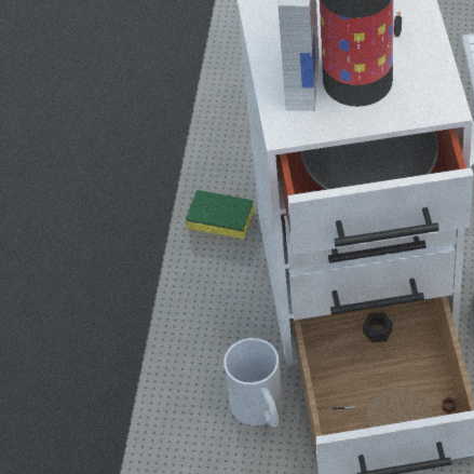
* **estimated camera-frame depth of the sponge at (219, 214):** 2.48 meters.
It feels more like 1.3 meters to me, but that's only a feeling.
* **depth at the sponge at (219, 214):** 2.48 meters.
